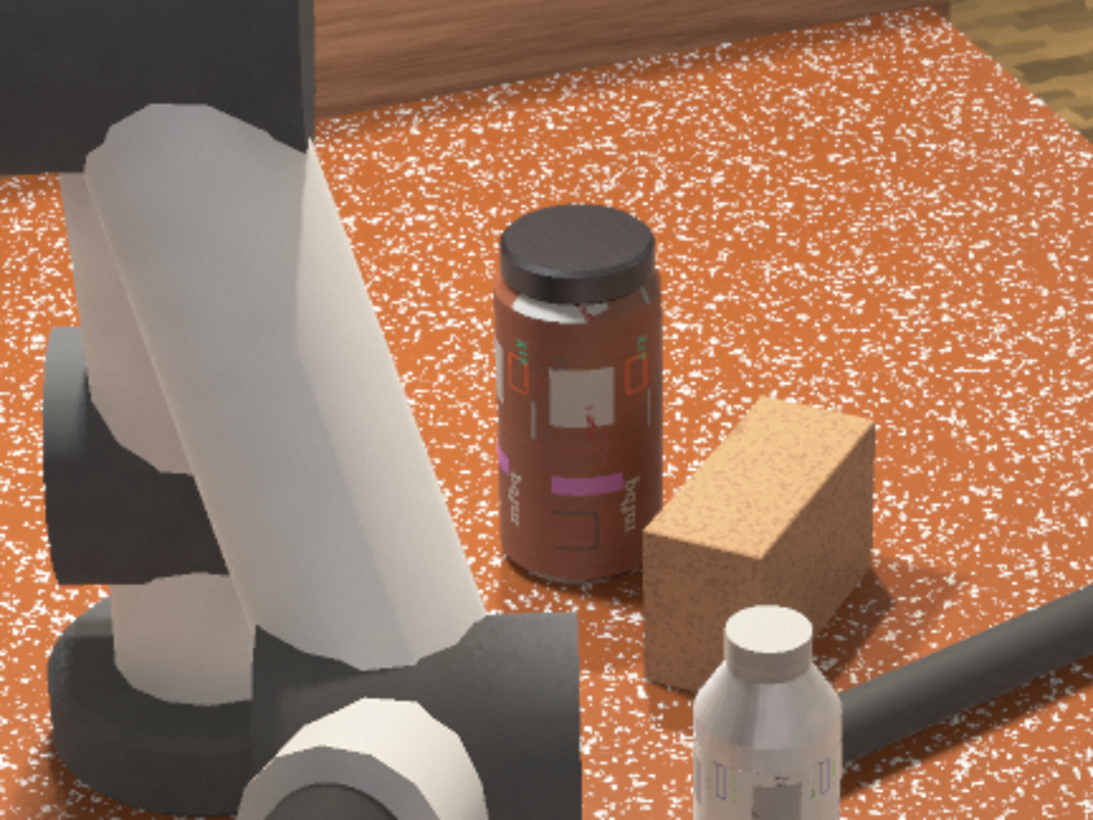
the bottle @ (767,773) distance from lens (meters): 1.45
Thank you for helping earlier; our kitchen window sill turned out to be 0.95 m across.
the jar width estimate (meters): 0.06
